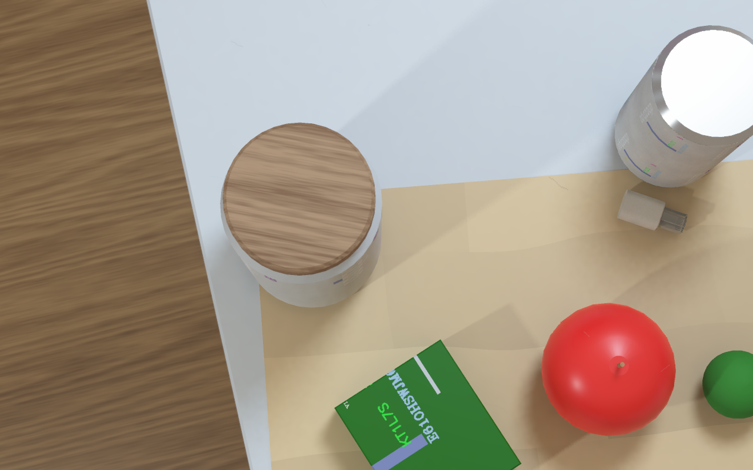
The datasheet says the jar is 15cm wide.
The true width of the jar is 15cm.
